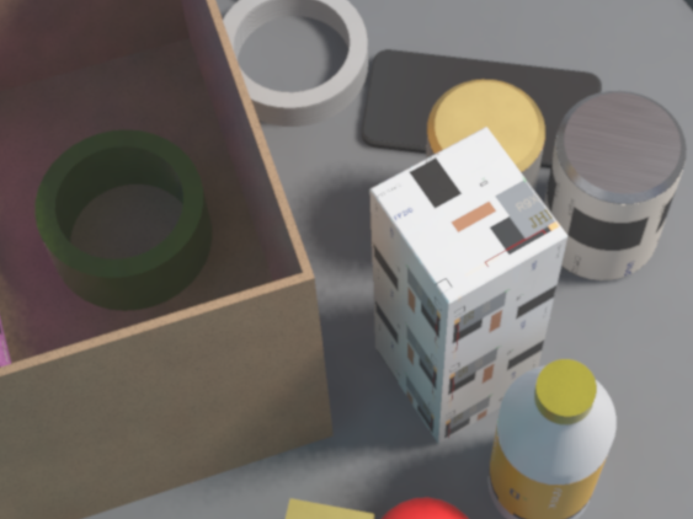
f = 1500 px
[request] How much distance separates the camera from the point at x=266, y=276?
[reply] 36.6 inches
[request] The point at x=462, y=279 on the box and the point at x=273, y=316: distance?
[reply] 3.6 inches
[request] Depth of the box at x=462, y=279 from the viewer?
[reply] 27.7 inches
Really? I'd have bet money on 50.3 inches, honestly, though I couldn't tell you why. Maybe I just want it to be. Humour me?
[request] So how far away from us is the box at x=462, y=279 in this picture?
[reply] 27.7 inches
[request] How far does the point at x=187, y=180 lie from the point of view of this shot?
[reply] 35.7 inches
